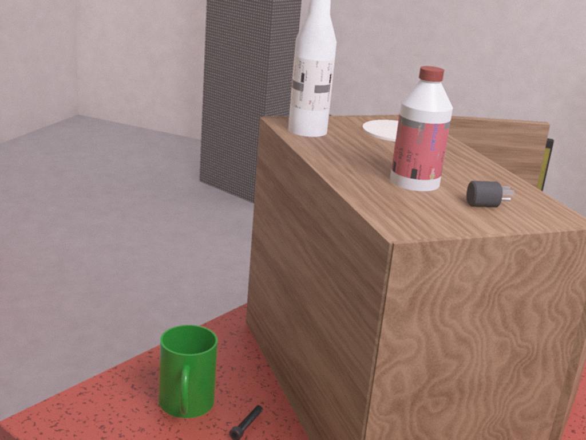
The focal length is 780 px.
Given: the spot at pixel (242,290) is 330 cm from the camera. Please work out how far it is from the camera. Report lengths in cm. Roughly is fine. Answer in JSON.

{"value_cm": 330}

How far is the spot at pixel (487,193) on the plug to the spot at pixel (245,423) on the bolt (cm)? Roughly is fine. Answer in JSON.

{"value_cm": 48}

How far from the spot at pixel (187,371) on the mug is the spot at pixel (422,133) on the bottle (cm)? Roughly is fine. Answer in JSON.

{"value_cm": 46}

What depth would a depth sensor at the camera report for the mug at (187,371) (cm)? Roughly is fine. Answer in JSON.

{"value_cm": 111}

